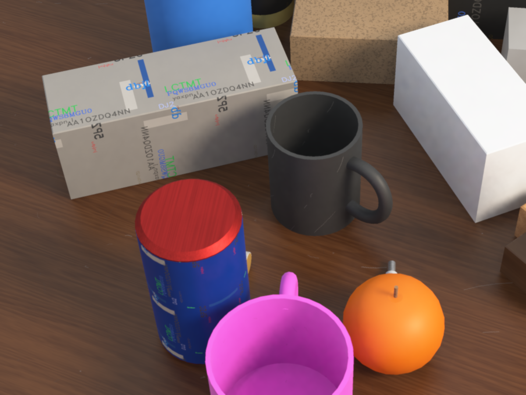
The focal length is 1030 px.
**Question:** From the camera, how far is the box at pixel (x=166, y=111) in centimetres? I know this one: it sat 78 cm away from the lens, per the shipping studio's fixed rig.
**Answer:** 78

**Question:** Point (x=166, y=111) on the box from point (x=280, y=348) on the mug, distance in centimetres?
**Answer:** 21

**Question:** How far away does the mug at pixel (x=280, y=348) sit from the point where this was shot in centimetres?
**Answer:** 70

